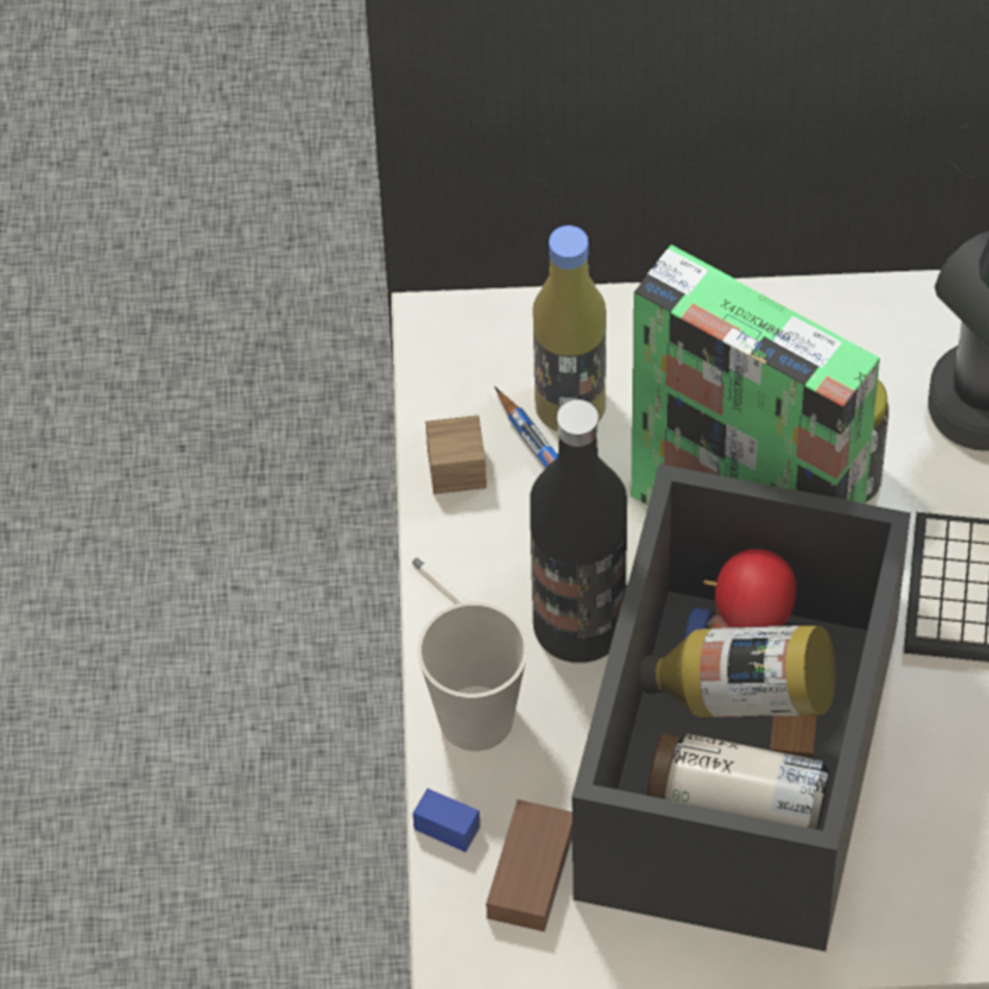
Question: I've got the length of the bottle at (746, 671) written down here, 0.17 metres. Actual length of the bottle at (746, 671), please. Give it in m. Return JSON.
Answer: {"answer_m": 0.17}

